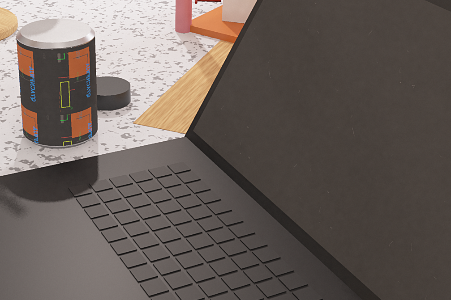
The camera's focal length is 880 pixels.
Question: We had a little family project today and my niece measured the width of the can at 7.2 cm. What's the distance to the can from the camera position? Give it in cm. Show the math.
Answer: Physical span ≈ 7.2 cm (given)
Edges: (20, 84), (96, 82)
Span in pixels = √((96 − 20)² + (84 − 82)²) = 76 px
Distance = focal length × physical span / span in pixels = 880 × 7.2 / 76 = 83.4 cm
